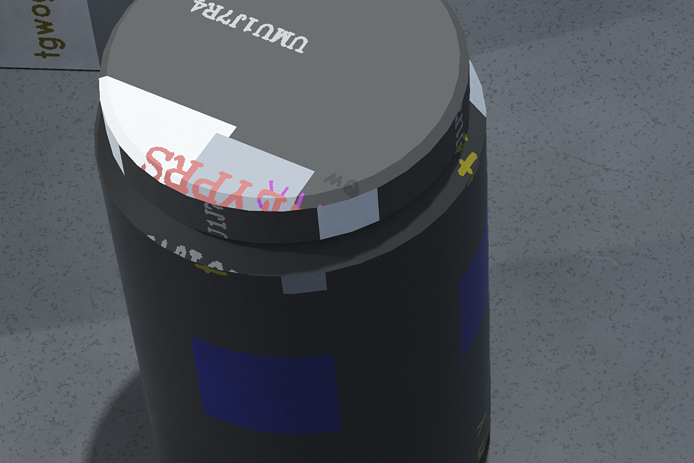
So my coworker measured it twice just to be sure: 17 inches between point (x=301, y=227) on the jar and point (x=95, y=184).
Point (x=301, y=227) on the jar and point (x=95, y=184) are 17 inches apart.
